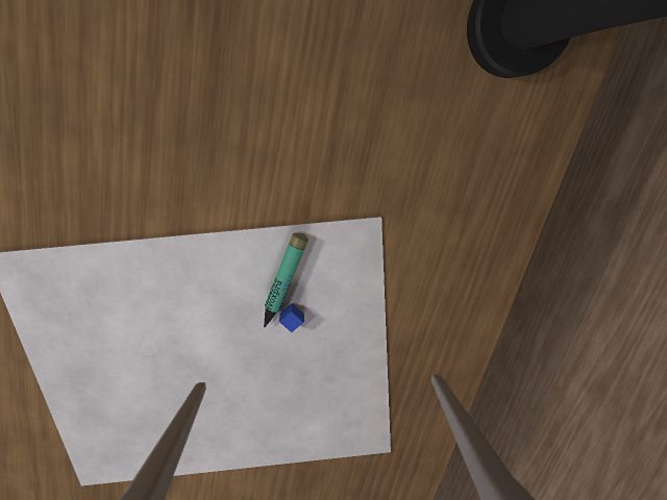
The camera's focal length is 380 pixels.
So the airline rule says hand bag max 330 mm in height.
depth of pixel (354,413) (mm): 481
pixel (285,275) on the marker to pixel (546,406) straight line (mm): 588
